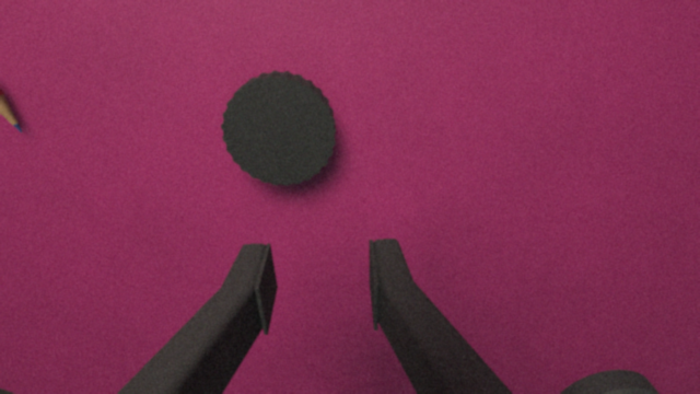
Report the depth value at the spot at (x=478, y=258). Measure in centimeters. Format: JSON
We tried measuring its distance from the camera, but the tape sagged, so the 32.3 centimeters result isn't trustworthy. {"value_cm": 25.3}
